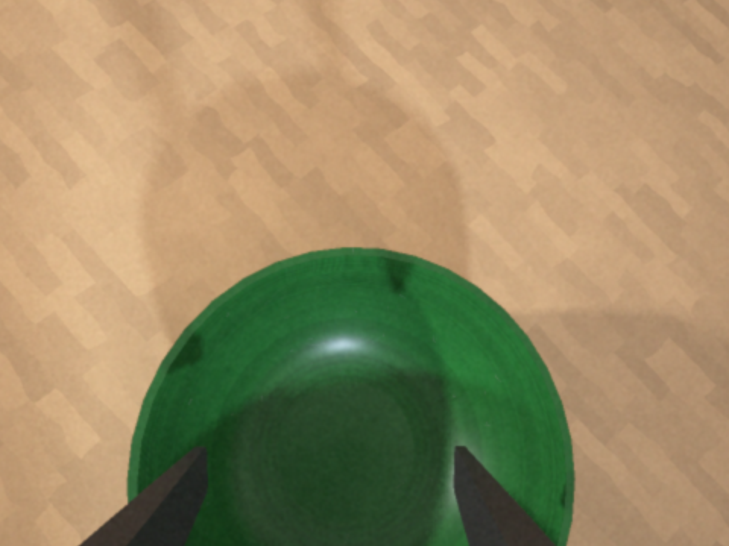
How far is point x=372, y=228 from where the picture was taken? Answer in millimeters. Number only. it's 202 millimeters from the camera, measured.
202
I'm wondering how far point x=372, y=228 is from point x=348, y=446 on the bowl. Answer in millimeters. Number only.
79
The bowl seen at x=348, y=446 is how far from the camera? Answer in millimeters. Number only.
178
